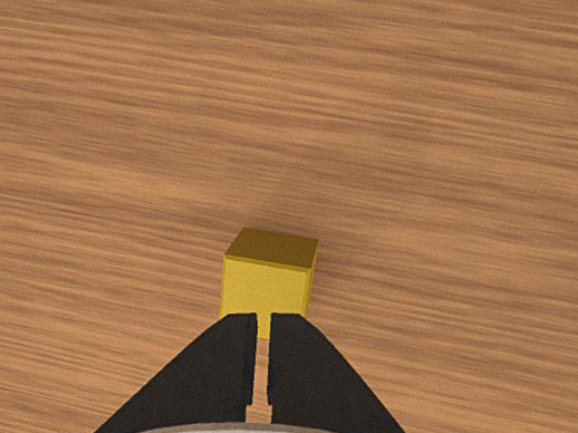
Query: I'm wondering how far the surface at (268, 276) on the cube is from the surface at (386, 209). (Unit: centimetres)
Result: approx. 6 centimetres
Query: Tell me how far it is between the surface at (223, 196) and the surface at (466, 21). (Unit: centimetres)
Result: approx. 12 centimetres
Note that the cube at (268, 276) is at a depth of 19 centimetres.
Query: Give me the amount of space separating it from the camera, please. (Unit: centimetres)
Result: 19 centimetres
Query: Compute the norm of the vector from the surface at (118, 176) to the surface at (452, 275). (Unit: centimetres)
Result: approx. 16 centimetres
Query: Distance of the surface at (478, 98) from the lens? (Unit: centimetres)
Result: approx. 19 centimetres
